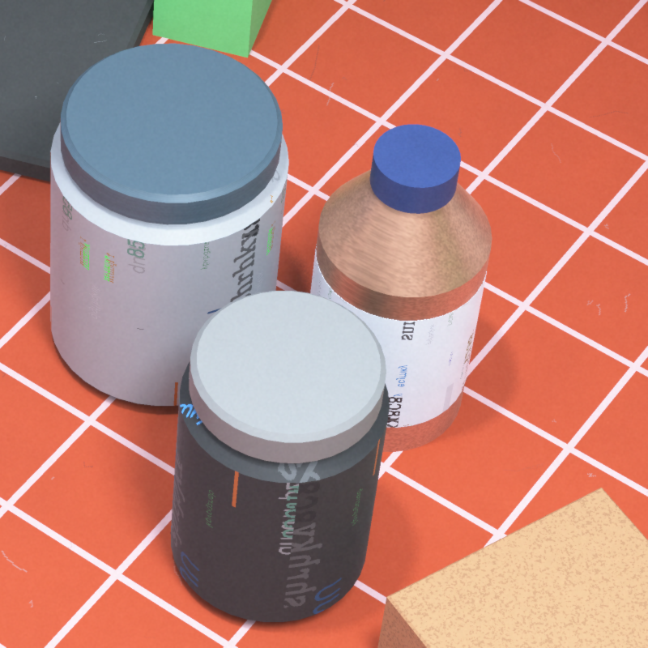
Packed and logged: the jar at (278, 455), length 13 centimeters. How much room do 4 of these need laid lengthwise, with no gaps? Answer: 52 centimeters
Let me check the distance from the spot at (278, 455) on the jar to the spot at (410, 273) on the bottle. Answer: 10.3 centimeters
